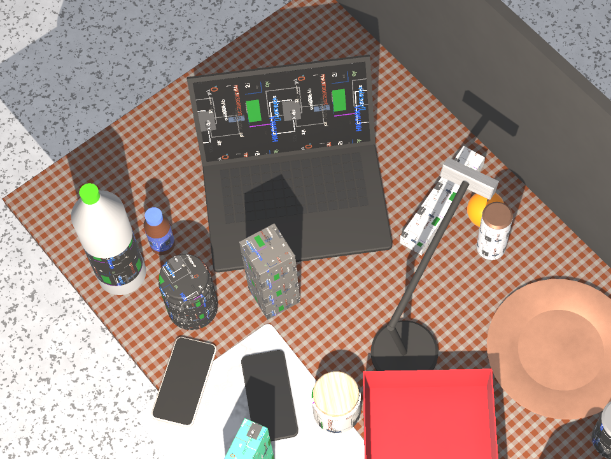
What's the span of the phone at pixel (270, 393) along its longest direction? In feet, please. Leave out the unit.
0.5
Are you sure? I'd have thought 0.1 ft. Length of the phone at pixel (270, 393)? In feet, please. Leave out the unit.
0.5
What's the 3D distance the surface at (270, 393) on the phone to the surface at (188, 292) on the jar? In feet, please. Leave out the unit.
0.7
